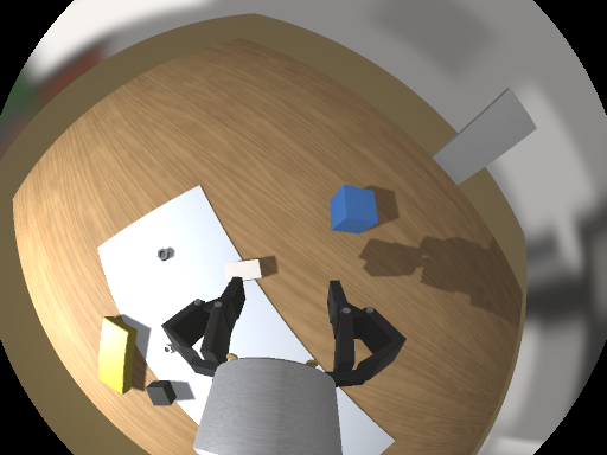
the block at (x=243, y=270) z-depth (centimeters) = 25.3
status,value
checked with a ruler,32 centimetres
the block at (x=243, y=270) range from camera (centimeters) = 32
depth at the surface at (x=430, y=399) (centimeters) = 33.3
